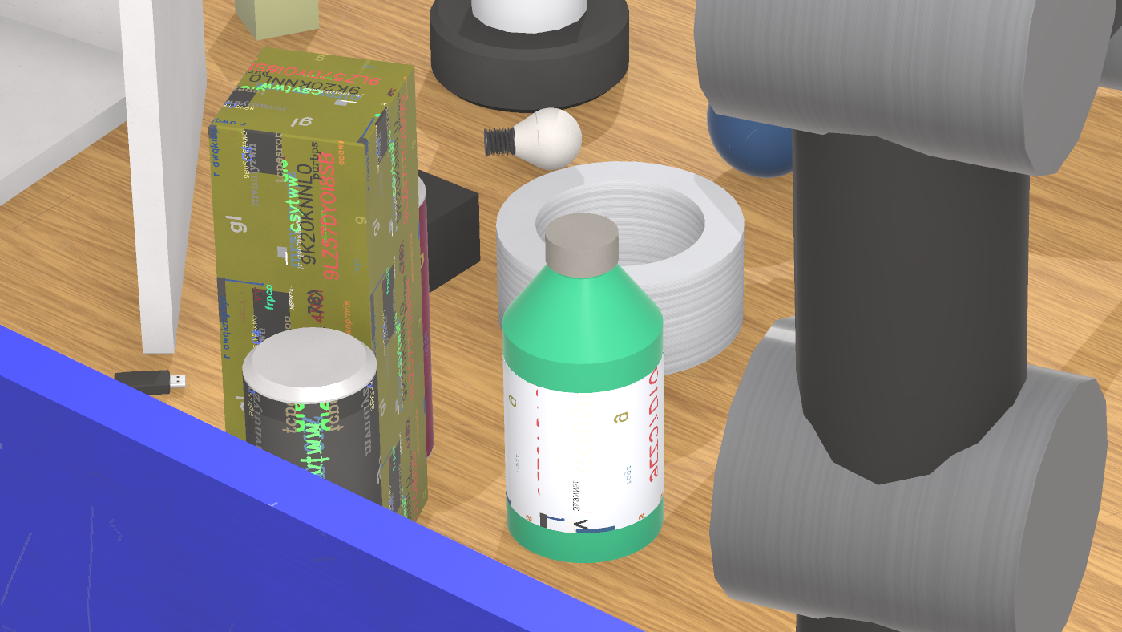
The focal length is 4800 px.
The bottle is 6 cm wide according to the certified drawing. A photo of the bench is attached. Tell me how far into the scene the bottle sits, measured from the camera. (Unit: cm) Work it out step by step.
Physical span ≈ 6.0 cm, as given
Opposite edges: (503, 387), (663, 387)
Span in the image = 663 − 503 = 160 px
Distance from the camera = focal length × physical span / span in the image = 4800 × 6.0 / 160 = 180.0 cm
